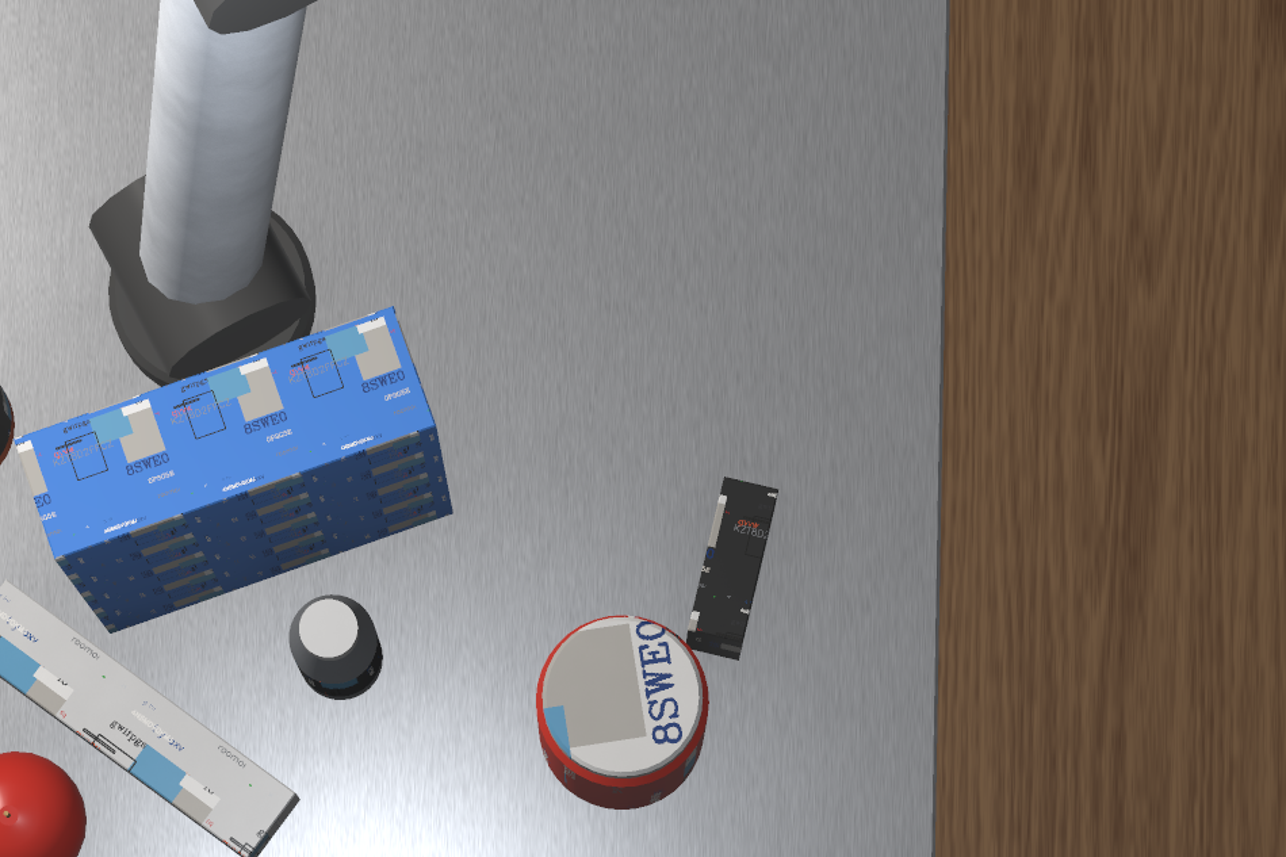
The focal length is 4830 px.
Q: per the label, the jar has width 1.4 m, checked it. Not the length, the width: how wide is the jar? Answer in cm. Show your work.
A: 1.4 m can't be right, so I'll go by the picture.
Depth: about 241.8 cm
Endpoints: (536, 712), (707, 712)
Apparent size = 707 - 536 = 171 px
Actual size = depth * apparent size / focal length = 241.8 * 171 / 4830 = 8.6 cm
